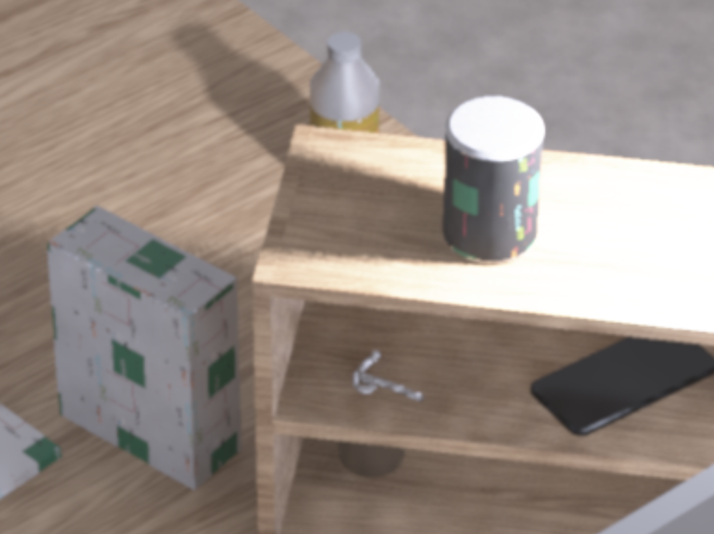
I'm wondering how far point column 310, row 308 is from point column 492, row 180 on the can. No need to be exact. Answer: Approx. 0.3 metres
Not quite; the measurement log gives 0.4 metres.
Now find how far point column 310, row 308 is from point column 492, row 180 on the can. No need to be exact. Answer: 0.4 metres
